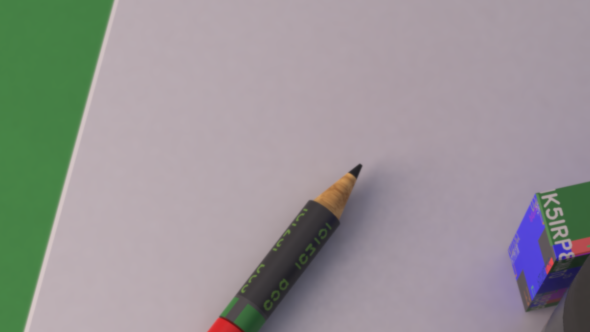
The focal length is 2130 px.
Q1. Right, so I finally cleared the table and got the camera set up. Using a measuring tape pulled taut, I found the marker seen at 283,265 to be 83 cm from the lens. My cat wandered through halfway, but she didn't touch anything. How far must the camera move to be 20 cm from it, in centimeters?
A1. 63 cm

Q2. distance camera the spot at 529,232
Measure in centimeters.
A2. About 80.5 cm

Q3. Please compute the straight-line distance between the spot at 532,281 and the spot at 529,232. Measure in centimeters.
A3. About 2.3 cm

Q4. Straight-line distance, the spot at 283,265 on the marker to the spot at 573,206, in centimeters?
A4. About 12.1 cm

